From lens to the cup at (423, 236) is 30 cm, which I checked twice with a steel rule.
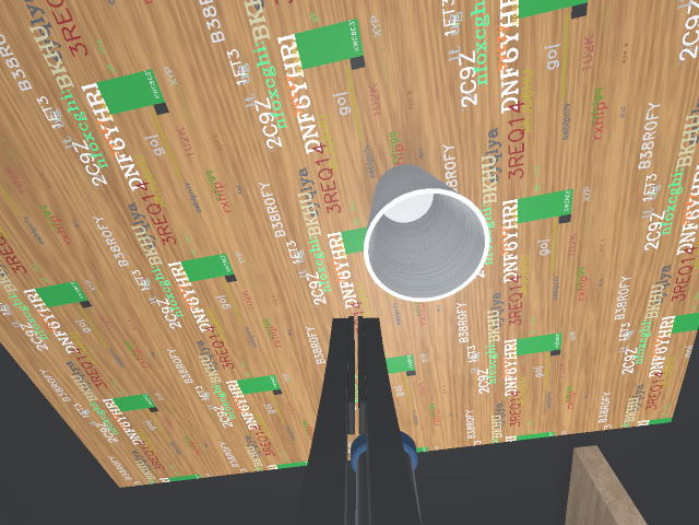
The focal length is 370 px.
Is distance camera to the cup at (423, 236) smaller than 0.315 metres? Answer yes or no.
yes

